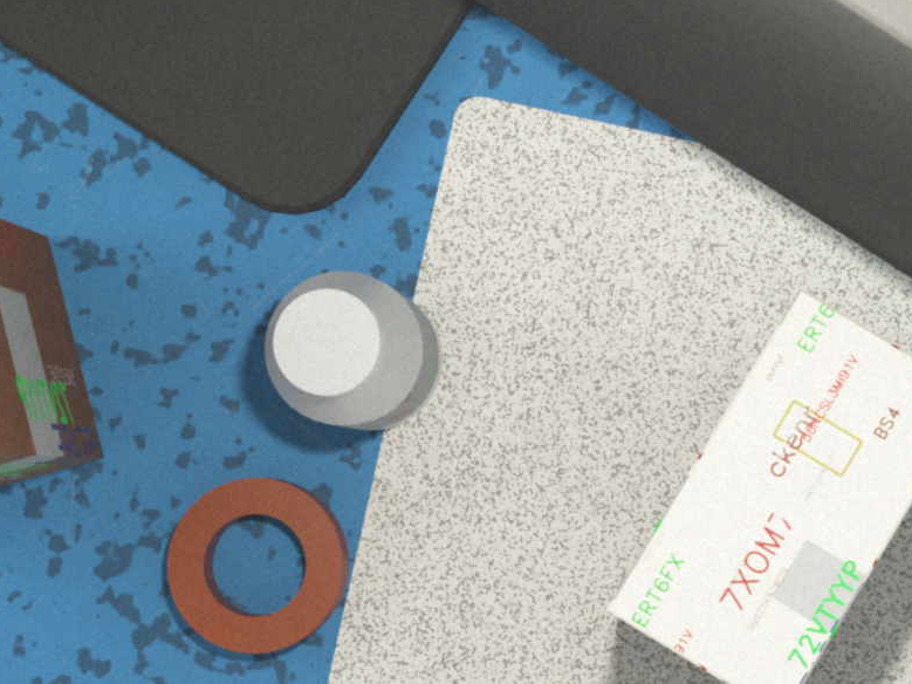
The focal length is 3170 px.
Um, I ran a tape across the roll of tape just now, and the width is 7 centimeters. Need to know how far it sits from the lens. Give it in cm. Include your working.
Real span ≈ 7.0 cm (as stated)
Edges: (168, 565), (348, 565)
Apparent span = 348 - 168 = 180 px
Distance = focal length × real span / apparent span = 3170 × 7.0 / 180 = 123.3 cm
